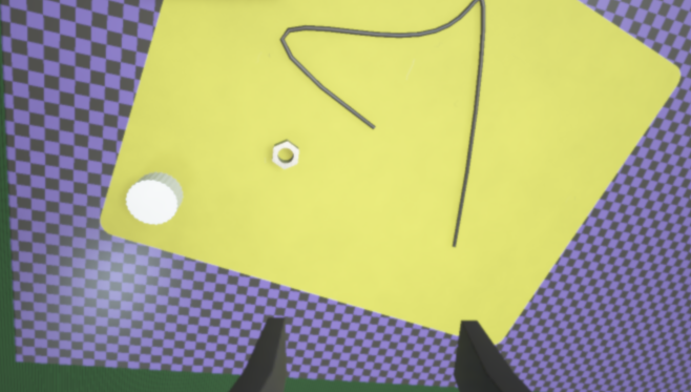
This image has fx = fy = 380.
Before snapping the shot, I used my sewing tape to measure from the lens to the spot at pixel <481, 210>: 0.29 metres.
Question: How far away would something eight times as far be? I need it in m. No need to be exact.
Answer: 2.32

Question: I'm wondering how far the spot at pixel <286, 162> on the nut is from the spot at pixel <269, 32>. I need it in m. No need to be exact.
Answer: 0.08

